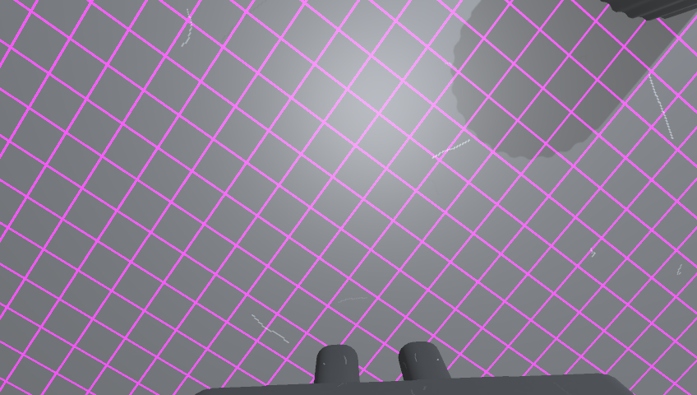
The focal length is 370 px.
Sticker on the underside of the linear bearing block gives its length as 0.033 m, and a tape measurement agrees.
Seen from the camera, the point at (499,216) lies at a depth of 0.133 m.
